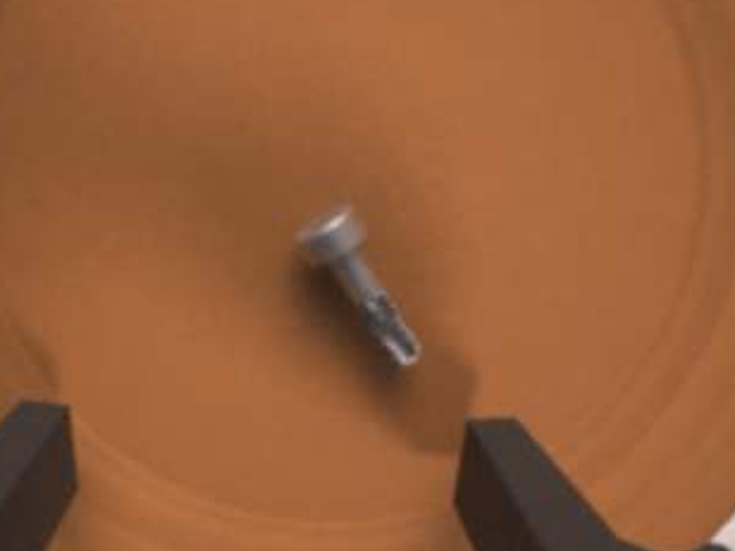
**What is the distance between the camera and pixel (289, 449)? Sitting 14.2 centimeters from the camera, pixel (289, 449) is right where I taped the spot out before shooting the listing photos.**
14.2 centimeters.

